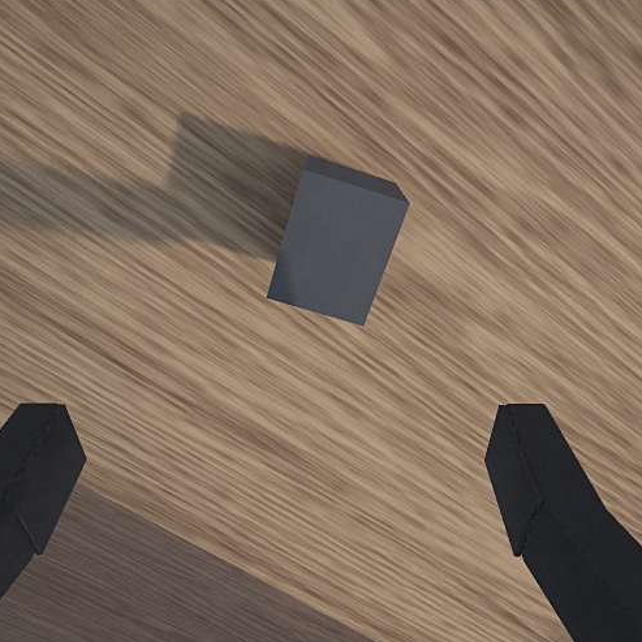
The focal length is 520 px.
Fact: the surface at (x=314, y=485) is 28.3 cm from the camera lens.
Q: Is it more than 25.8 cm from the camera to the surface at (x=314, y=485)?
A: Yes.
